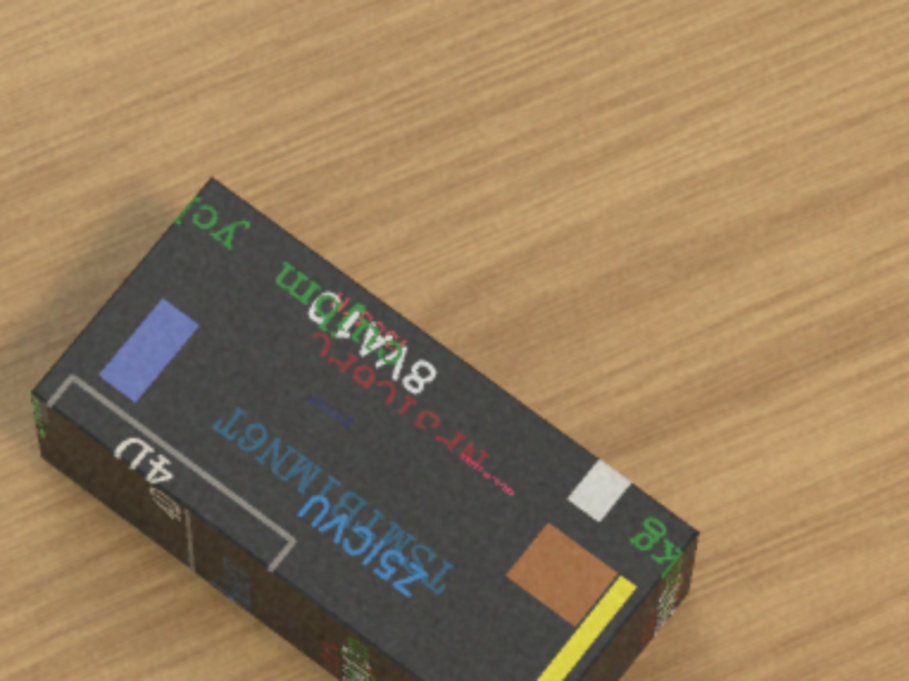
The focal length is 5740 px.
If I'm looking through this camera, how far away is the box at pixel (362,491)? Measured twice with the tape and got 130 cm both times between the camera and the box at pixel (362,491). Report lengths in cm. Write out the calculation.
Depth = 130.0 cm (from the question)
Answer: 130.0 cm
